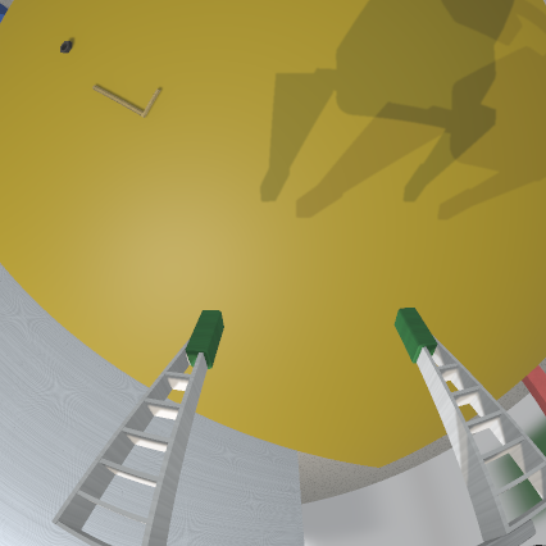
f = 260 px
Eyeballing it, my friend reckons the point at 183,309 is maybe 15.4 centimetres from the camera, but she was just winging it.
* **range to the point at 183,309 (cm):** 20.4
